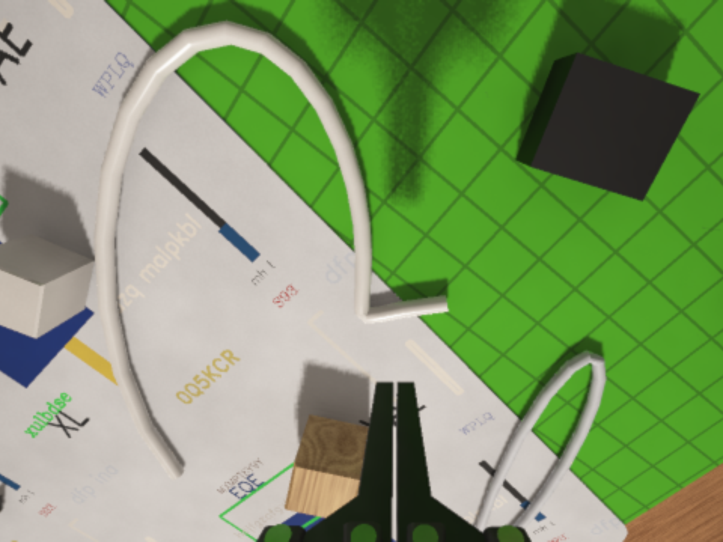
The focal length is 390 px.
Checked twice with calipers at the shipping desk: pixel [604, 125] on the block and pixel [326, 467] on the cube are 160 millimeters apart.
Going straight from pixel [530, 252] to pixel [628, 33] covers 77 millimeters.
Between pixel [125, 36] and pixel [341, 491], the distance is 184 millimeters.
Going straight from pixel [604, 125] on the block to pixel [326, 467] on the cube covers 160 millimeters.
